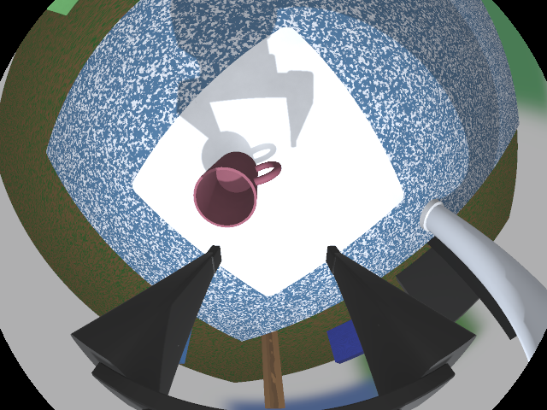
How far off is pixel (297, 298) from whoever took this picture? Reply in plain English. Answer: The camera sees pixel (297, 298) at a depth of 0.46 m.
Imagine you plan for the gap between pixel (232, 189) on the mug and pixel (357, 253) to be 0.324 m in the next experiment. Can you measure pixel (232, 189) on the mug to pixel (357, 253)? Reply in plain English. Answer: The straight-line distance between pixel (232, 189) on the mug and pixel (357, 253) is 0.322 m.
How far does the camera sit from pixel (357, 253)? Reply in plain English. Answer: The camera is separated from pixel (357, 253) by 0.407 m.
